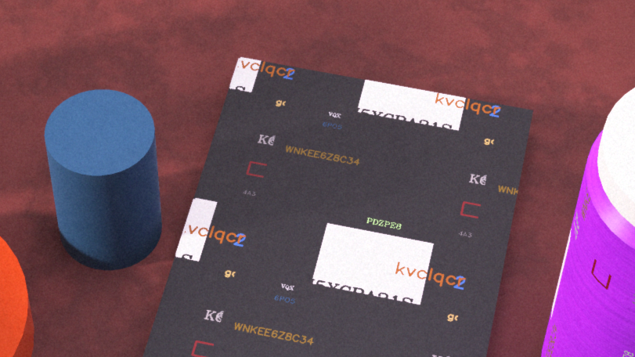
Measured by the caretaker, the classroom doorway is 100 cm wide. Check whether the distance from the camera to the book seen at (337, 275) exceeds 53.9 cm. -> yep
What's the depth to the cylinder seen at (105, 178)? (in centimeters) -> around 71.2 cm
